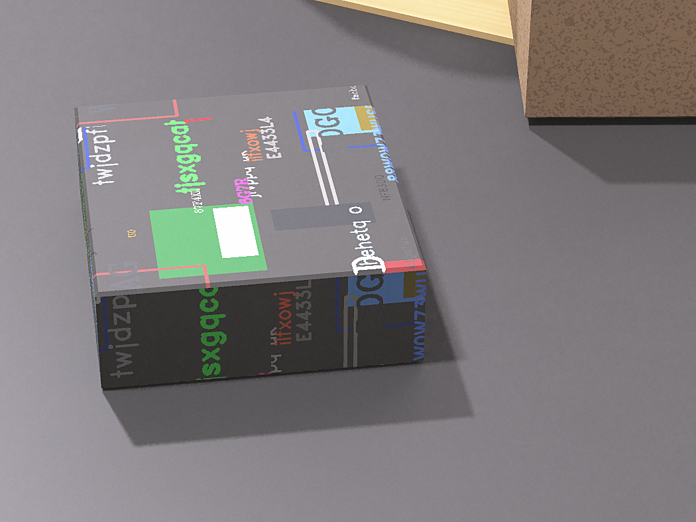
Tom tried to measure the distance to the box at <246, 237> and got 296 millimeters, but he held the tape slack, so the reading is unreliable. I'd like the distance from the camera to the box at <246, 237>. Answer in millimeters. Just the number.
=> 528
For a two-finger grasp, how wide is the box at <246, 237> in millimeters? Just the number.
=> 75
